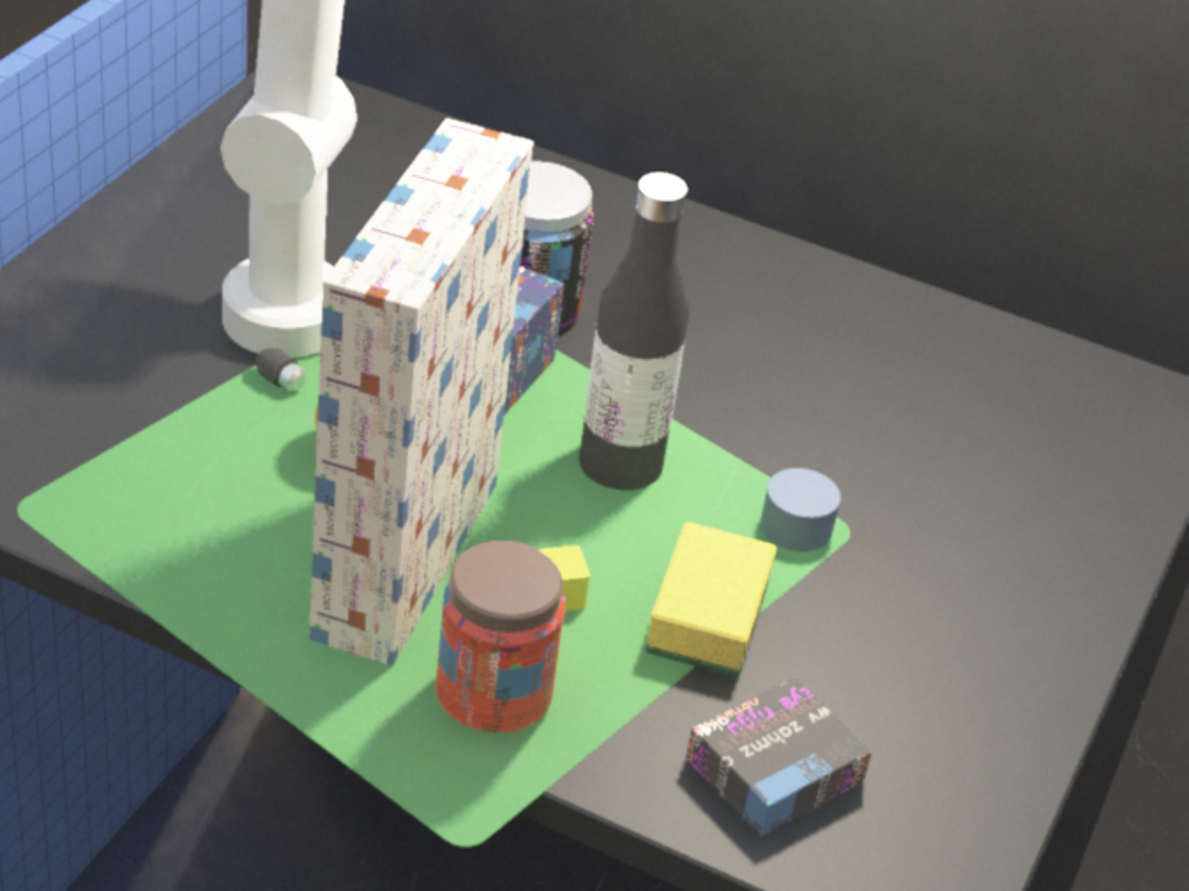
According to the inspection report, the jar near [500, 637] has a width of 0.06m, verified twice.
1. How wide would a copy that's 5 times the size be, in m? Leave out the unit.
0.3
